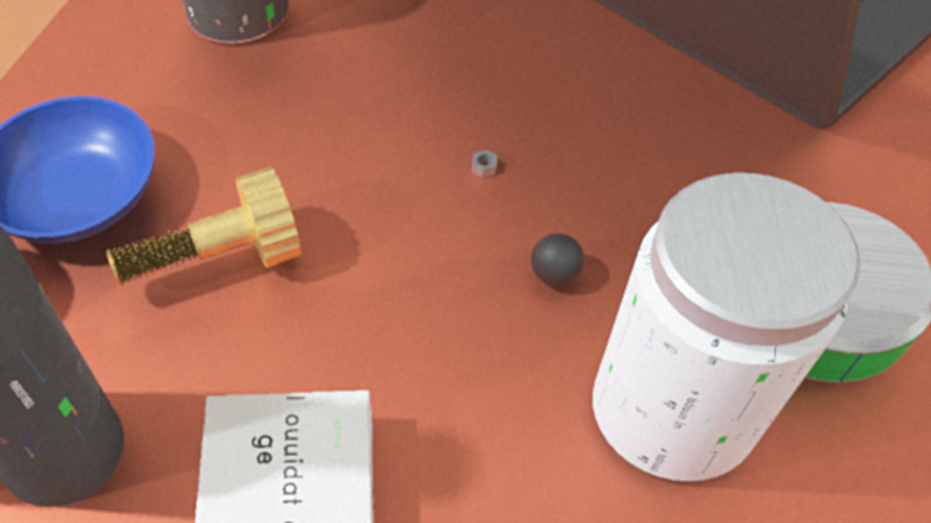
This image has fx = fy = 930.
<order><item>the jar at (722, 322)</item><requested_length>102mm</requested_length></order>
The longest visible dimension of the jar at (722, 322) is 135mm.
